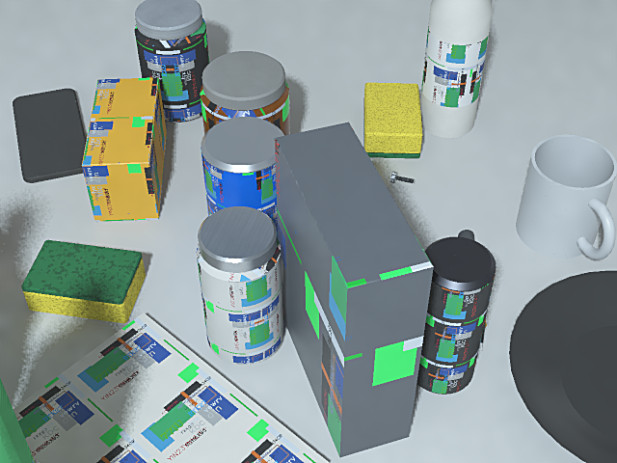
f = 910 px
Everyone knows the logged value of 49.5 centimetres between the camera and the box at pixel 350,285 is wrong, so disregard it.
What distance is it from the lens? Roughly 54.9 centimetres.
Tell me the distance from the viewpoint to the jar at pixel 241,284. Close to 67.1 centimetres.
